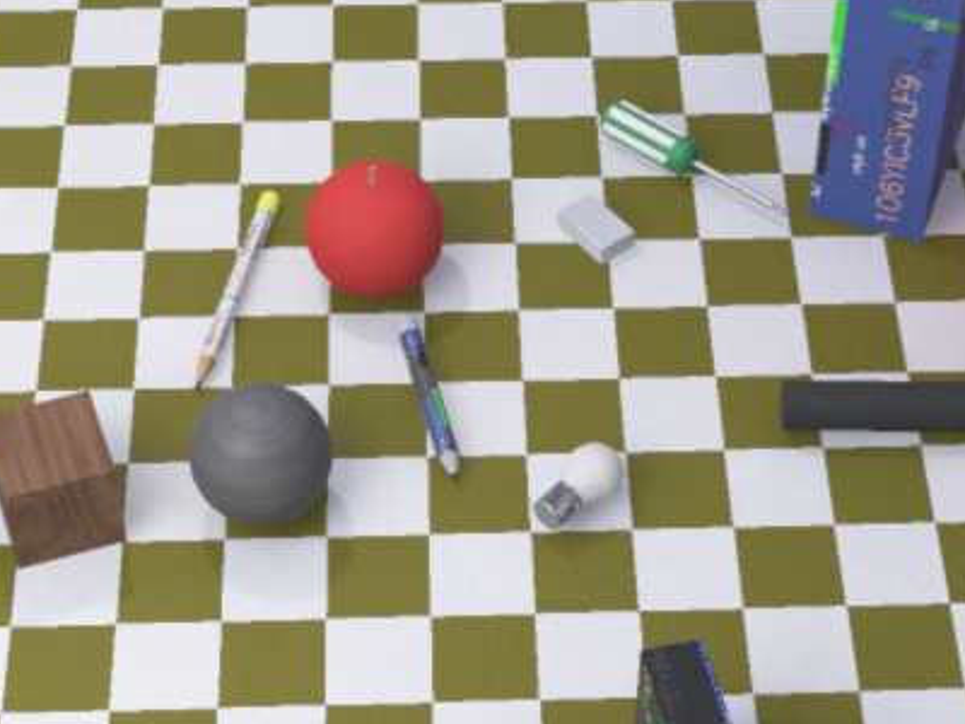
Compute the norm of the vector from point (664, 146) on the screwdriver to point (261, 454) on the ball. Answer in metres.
roughly 0.32 meters
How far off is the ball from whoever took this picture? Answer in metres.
roughly 1.21 meters
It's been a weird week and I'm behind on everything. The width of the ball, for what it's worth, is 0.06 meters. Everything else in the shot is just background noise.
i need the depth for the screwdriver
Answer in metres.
roughly 1.3 meters
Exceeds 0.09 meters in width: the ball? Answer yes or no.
no
